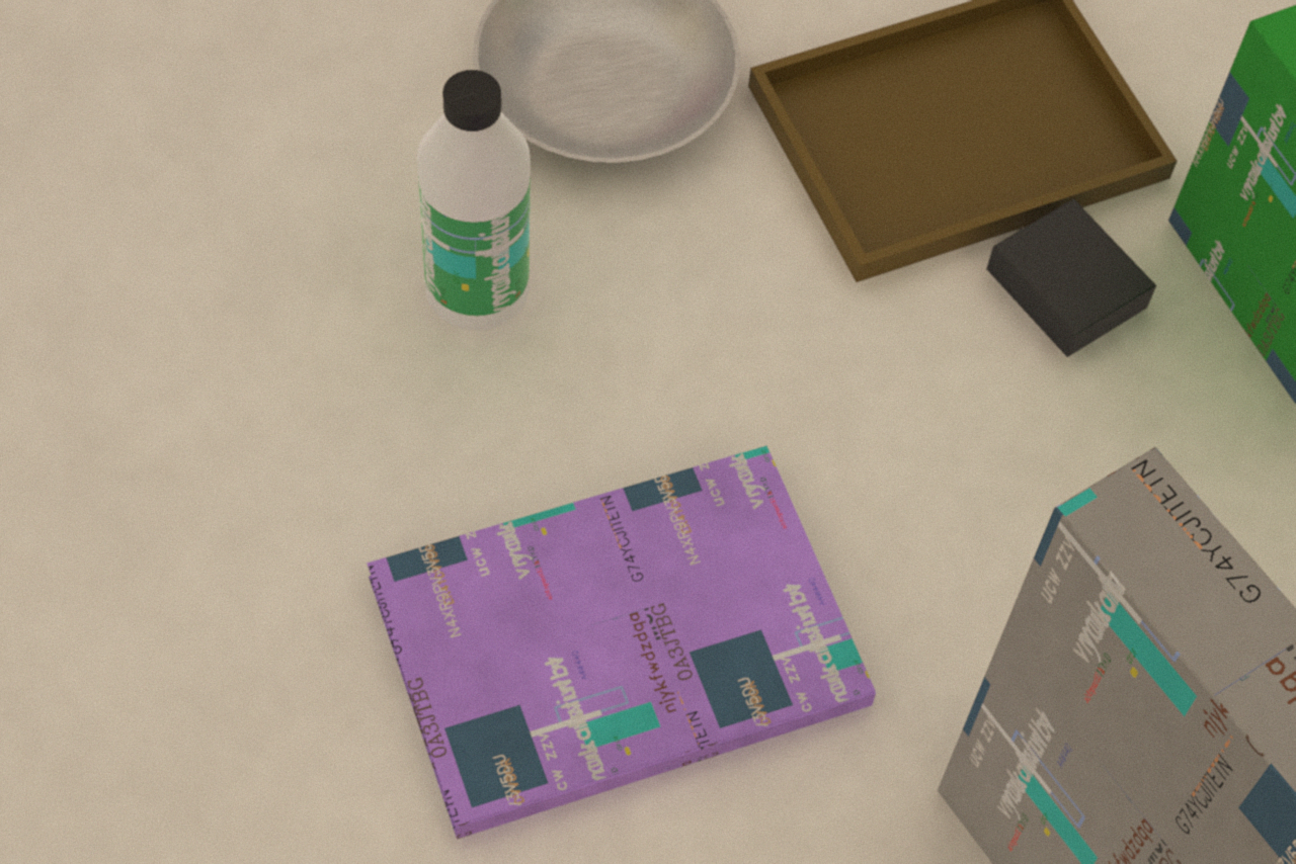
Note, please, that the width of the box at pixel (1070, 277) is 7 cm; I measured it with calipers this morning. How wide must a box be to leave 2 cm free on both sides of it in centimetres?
11 cm.

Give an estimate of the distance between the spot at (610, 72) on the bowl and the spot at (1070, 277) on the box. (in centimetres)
28 cm.

